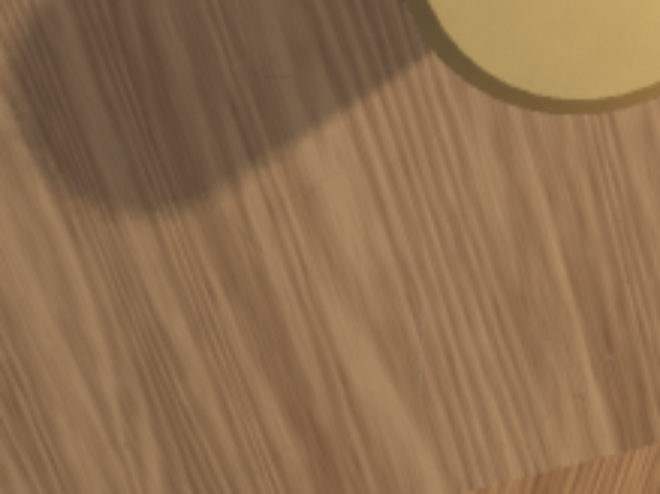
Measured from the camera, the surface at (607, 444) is 38.6 centimetres away.
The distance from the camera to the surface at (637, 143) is 34.9 centimetres.
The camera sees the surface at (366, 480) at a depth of 39 centimetres.
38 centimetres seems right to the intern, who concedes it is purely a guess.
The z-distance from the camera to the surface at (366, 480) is 39 centimetres.
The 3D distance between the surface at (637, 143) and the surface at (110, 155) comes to 14.5 centimetres.
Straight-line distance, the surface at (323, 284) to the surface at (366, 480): 6.7 centimetres.
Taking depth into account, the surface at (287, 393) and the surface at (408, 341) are 3.9 centimetres apart.
